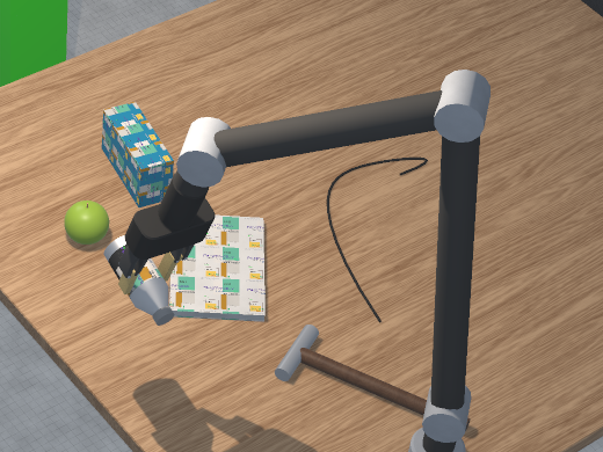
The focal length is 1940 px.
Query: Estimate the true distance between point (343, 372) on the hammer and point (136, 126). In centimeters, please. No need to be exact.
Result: 59 cm
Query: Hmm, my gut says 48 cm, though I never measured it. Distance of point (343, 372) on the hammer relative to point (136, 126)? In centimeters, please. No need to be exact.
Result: 59 cm
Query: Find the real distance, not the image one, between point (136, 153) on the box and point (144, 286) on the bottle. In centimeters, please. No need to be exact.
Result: 51 cm
